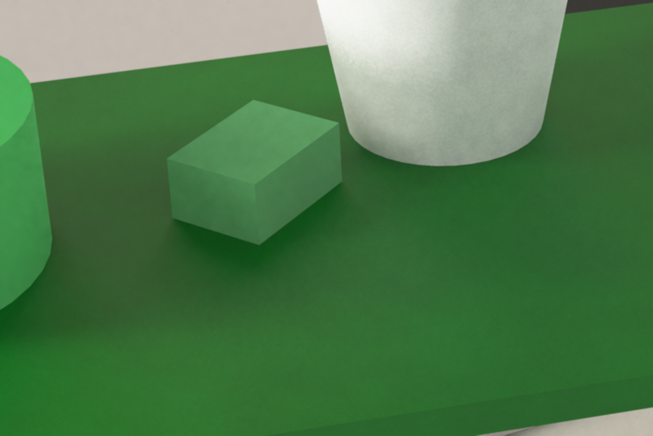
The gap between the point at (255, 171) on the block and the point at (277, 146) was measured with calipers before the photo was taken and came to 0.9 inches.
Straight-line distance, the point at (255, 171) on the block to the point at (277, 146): 0.9 inches.
